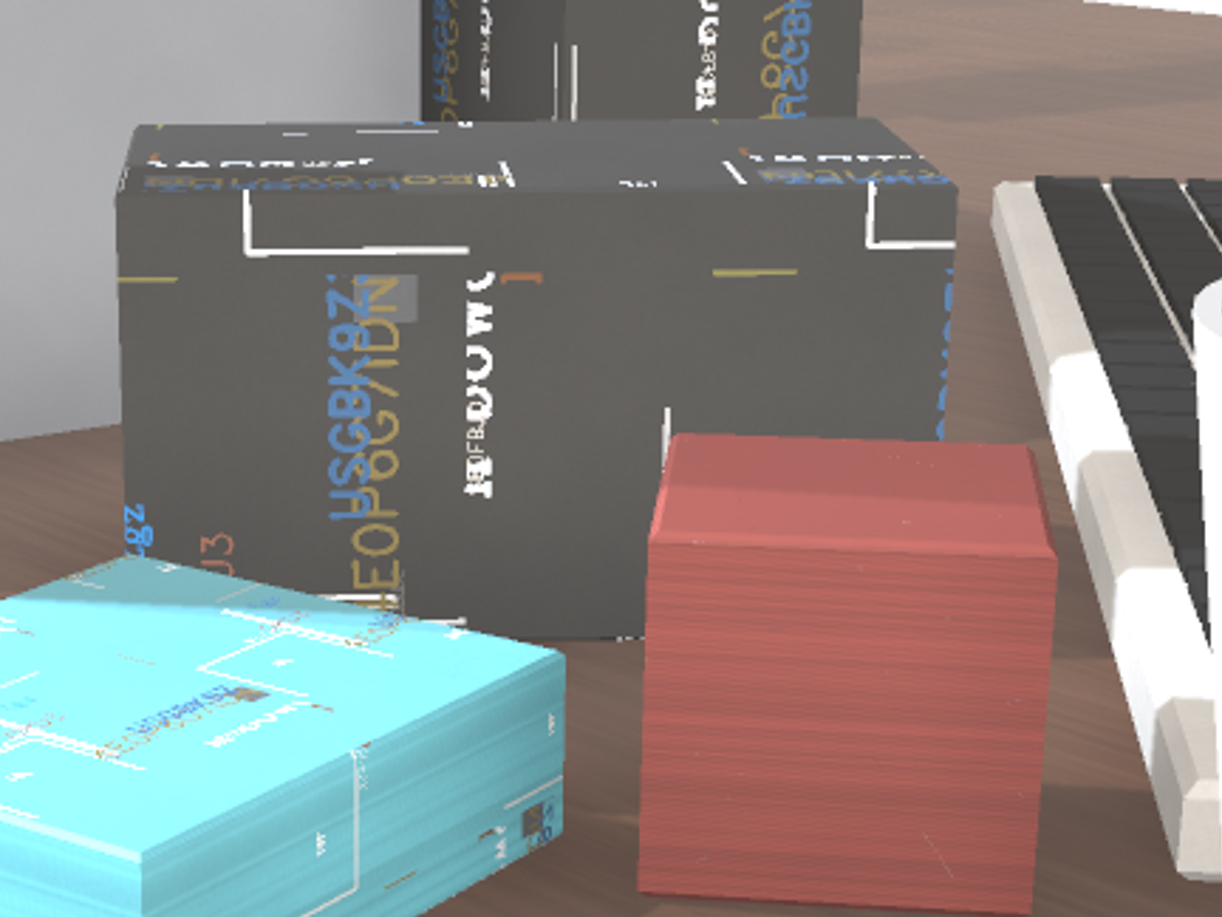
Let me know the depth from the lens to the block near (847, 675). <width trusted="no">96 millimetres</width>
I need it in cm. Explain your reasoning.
Actual size ≈ 4.8 cm
Edge pixels: (646, 664), (1047, 683)
Apparent size = √((1047 - 646)² + (683 - 664)²) = 401 px
Focal length ≈ 2990 px
Depth = focal length × actual size / apparent size = 2990 × 4.8 / 401 = 35.8 cm
